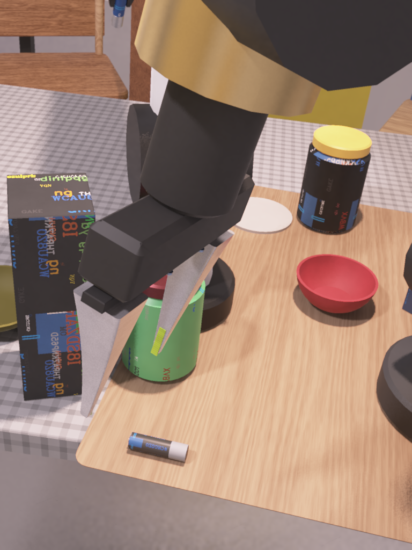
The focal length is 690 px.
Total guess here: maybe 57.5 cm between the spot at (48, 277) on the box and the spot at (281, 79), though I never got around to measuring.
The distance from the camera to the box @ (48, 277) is 55.1 cm.
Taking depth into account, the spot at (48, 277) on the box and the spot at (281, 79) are 33.3 cm apart.
